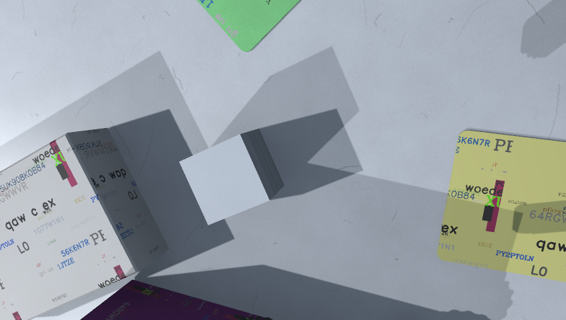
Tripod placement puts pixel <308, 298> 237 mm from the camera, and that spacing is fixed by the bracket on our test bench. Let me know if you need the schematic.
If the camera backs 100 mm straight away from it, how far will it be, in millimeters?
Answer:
Going by the figure you gave, it's 337 mm.
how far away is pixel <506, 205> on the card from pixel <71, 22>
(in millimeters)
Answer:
257 mm
